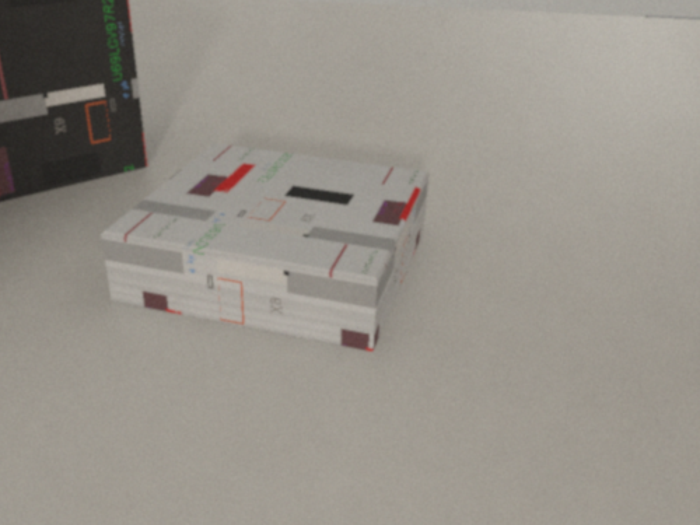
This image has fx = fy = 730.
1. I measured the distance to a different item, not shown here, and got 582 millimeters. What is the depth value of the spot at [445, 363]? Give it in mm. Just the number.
205
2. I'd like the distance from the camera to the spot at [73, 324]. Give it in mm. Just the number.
215
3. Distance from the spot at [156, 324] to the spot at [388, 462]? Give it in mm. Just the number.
85
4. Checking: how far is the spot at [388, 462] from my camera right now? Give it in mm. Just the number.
171
